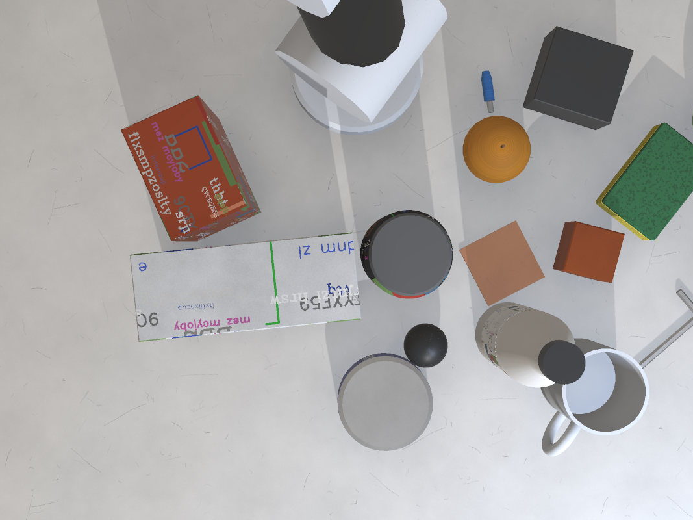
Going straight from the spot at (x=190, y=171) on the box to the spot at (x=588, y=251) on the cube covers 359 millimeters.
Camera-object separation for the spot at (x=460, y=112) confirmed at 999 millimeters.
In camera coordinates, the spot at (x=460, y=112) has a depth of 999 millimeters.
